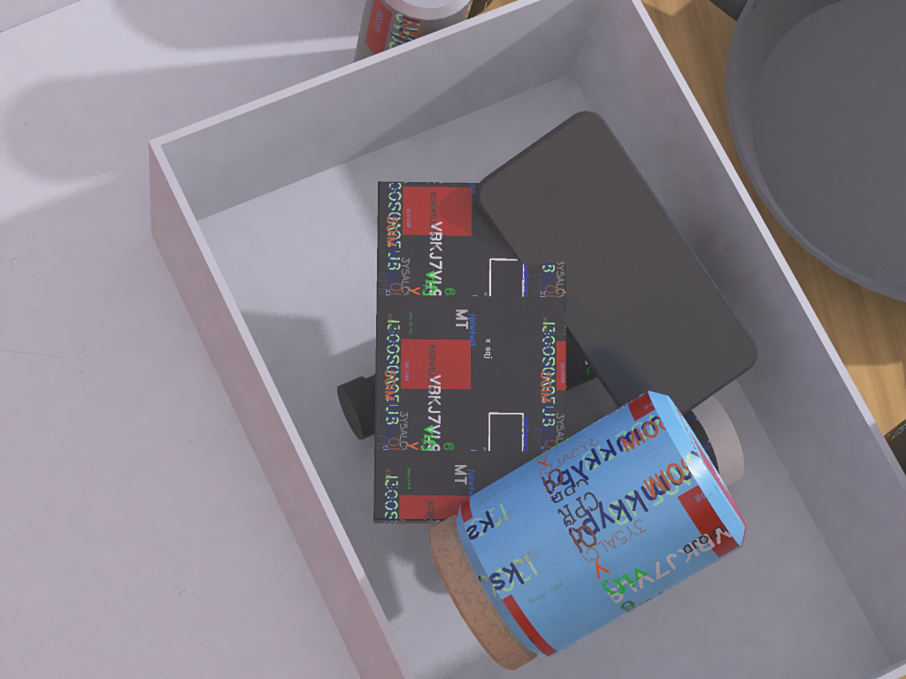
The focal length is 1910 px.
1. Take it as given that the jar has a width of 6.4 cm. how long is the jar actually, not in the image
~10.4 cm
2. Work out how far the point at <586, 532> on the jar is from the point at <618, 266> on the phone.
~12.7 cm
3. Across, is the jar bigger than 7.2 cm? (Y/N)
N
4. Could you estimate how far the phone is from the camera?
~74.7 cm
